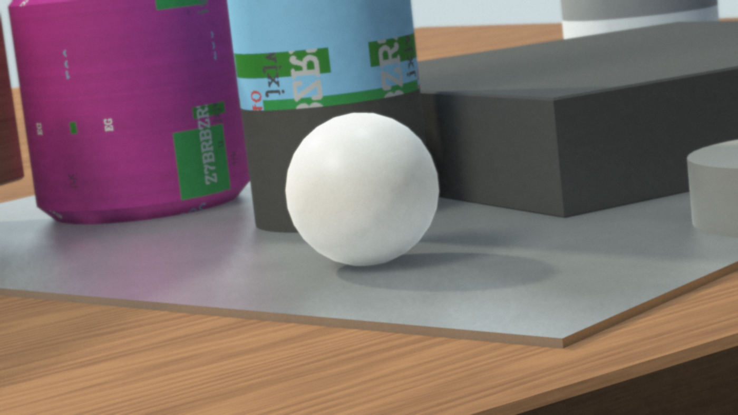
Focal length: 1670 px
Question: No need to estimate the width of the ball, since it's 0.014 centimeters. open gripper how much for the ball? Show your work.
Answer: 0.014 centimeters can't be right, so I'll go by the picture.
Depth ≈ 45.9 cm
Edges: (285, 189), (438, 189)
Apparent span = 438 − 285 = 153 px
Actual span = depth × apparent span ÷ focal length = 45.9 × 153 ÷ 1670 = 4.2 cm
